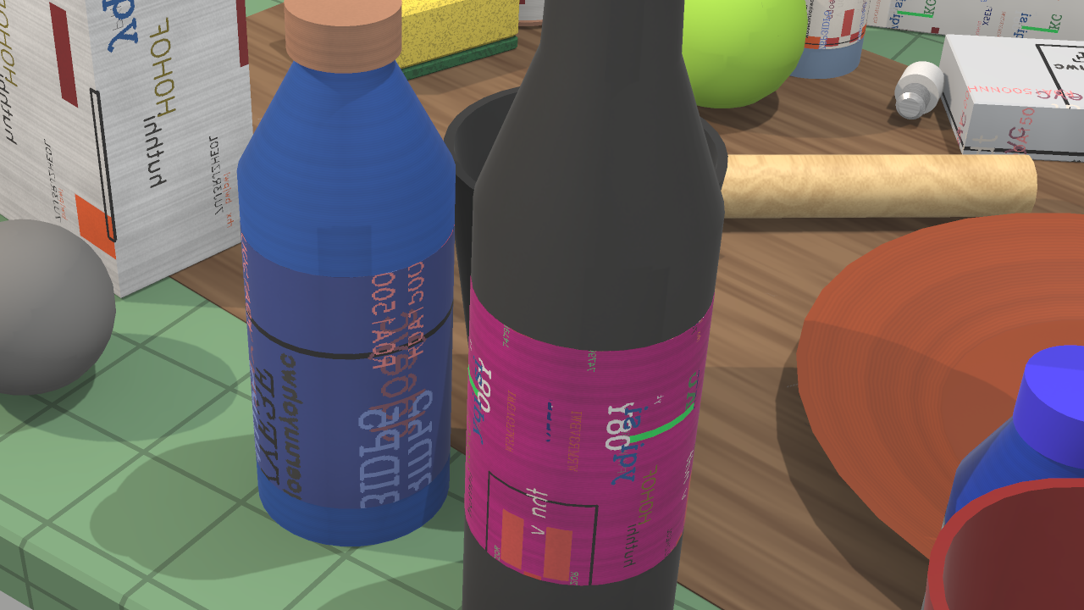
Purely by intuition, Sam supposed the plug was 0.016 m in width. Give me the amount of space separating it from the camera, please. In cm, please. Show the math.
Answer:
Real span: about 1.9 cm
Edges: (898, 80), (937, 100)
Span in the image = sqrt((937 - 898)^2 + (100 - 80)^2) = 44 px
Focal length: about 1650 px
Depth = focal length * real span / span in the image = 1650 * 1.9 / 44 = 71.2 cm
